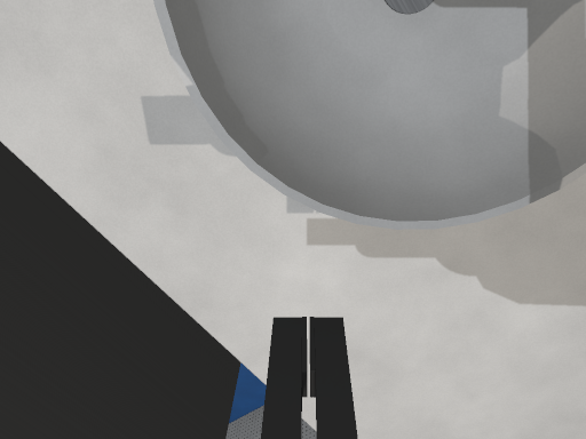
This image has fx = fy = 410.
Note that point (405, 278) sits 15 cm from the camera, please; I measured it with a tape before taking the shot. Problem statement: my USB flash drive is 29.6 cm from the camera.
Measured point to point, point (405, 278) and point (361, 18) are 8.8 cm apart.
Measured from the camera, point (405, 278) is 15 cm away.
